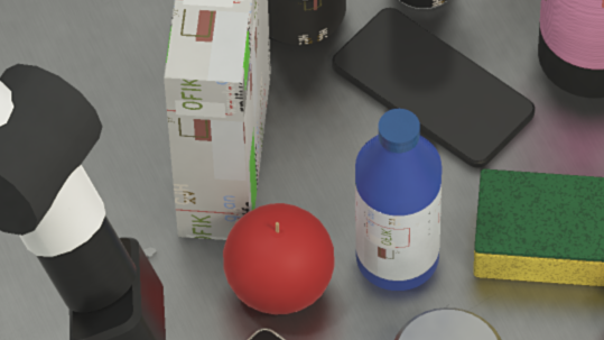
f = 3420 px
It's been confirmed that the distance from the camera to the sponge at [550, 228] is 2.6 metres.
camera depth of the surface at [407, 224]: 2.54 metres.
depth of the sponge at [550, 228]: 2.6 metres.
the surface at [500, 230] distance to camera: 2.6 metres.
